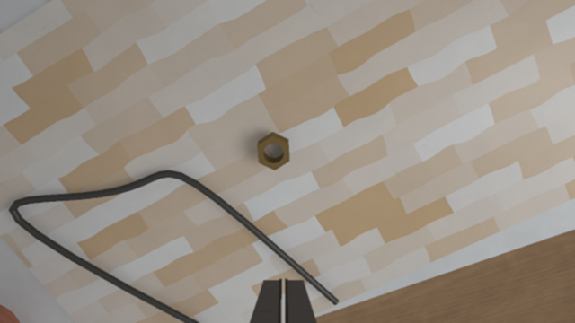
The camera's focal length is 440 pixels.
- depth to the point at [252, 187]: 0.383 meters
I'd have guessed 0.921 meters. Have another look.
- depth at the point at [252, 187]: 0.383 meters
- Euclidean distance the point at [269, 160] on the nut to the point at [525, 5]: 0.229 meters
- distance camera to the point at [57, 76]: 0.351 meters
